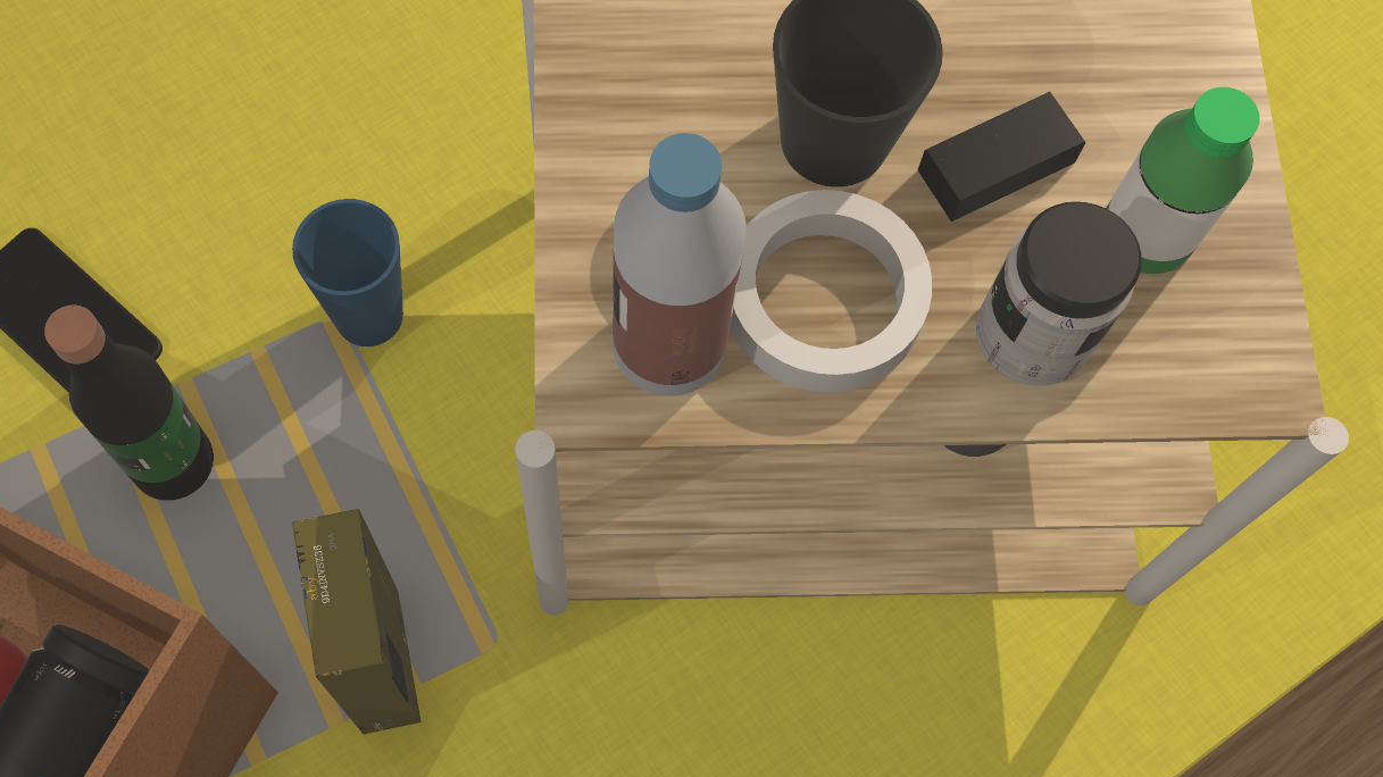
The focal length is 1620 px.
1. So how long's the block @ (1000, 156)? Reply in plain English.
The span of the block @ (1000, 156) along its longest direction is 8.2 cm.
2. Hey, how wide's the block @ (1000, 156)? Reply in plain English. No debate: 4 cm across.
Measured across, the block @ (1000, 156) comes to 4 cm.
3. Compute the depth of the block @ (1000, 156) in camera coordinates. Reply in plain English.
Seen from the camera, the block @ (1000, 156) lies at a depth of 85.6 cm.
